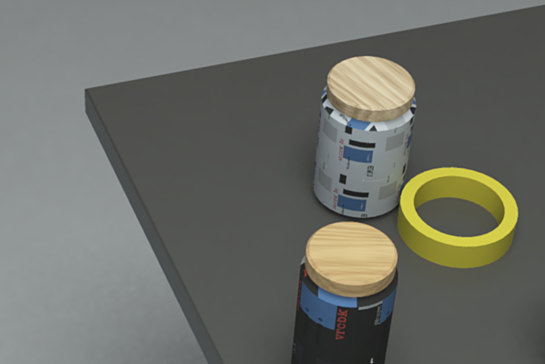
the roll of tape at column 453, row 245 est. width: 10 centimetres
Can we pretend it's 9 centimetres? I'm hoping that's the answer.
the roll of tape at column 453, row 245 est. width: 10 centimetres
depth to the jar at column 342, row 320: 99 centimetres
